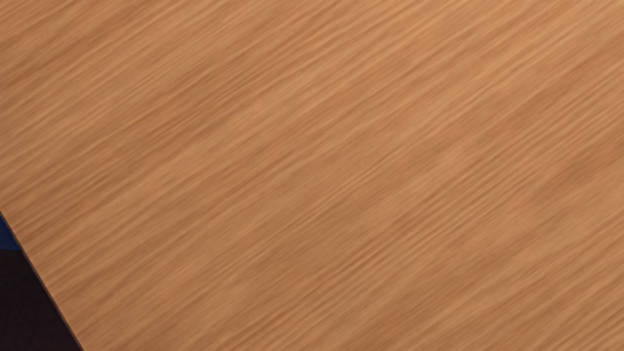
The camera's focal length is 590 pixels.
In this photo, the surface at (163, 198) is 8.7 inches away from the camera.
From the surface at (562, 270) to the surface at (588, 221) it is 0.8 inches.
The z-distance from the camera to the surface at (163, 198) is 8.7 inches.
